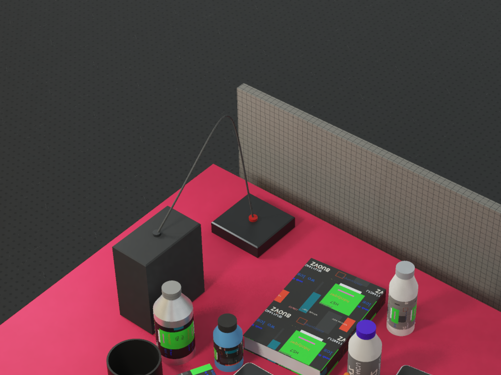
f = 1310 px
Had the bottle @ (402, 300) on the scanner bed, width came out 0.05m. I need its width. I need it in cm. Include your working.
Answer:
True size ~ 5.0 cm (as stated)
There's nothing to calculate: the width is 5.0 cm.
